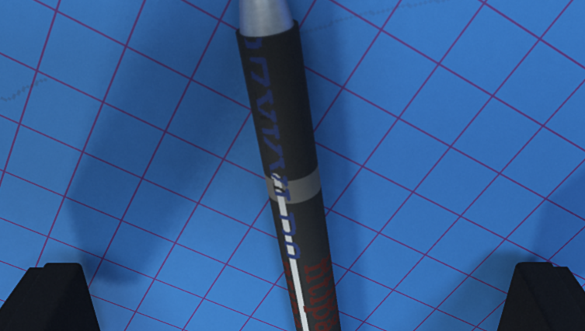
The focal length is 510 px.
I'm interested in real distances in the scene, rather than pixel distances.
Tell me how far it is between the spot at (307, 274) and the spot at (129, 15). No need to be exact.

2in.

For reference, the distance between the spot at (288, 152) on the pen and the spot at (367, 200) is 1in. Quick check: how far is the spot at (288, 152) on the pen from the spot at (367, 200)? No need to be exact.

1in.

